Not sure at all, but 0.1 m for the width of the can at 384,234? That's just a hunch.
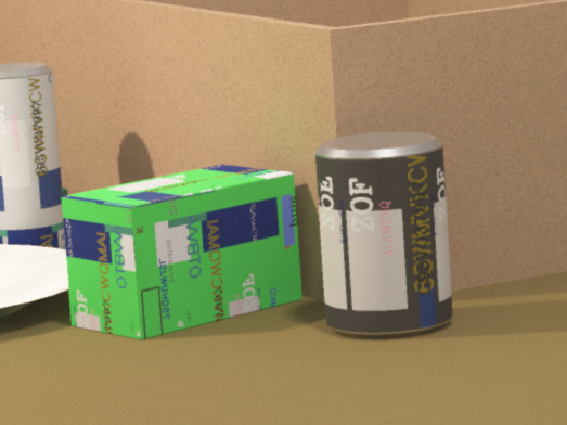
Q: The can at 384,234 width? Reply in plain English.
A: 0.07 m, roughly.
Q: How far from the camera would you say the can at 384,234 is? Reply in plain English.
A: The depth is 1.55 m.
